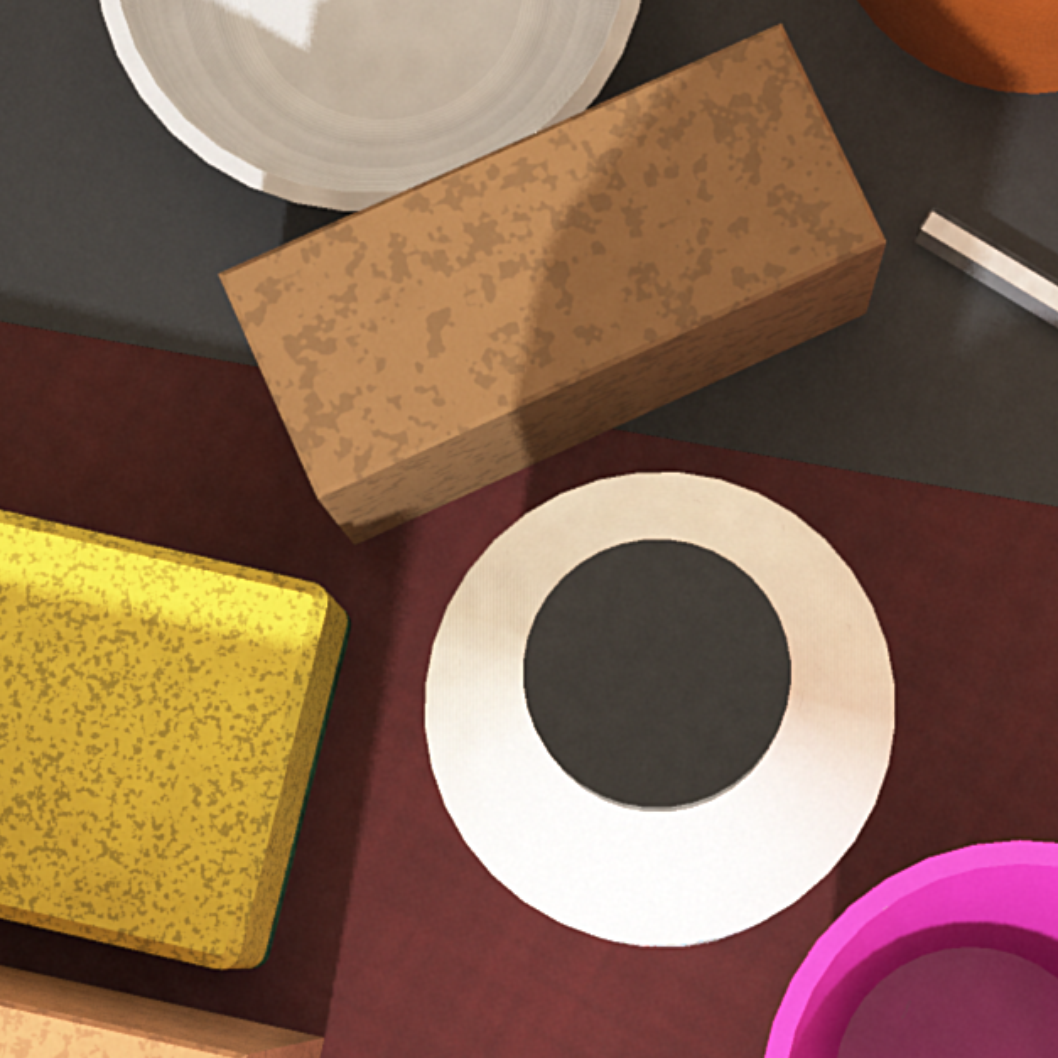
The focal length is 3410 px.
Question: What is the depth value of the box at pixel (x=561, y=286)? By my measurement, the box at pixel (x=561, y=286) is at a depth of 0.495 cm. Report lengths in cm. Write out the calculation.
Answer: 0.495 cm can't be right, so I'll go by the picture.
Real size ≈ 9.0 cm
Endpoints: (281, 411), (846, 159)
Apparent size = √((846 − 281)² + (411 − 159)²) = 619 px
Distance = focal length × real size ÷ apparent size = 3410 × 9.0 ÷ 619 = 49.6 cm
